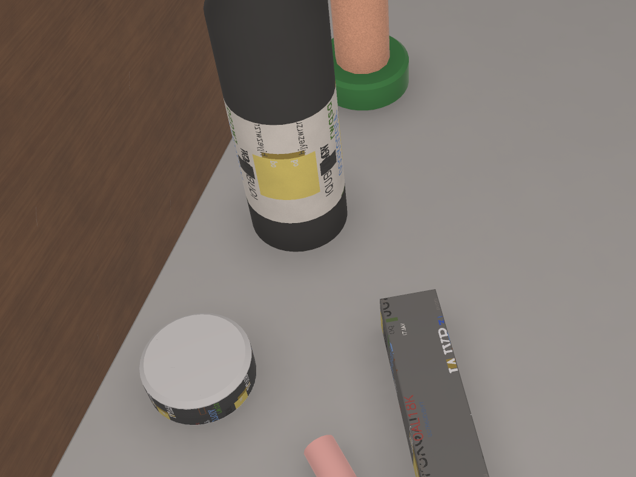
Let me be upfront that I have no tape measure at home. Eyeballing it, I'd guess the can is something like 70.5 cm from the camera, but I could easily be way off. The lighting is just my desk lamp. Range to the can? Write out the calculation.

Real size ≈ 8.3 cm
Edge pixels: (147, 394), (249, 343)
Size in pixels = √((249 - 147)² + (394 - 343)²) = 114 px
Focal length ≈ 850 px
Depth = focal length · real size / size in pixels = 850 · 8.3 / 114 = 61.9 cm
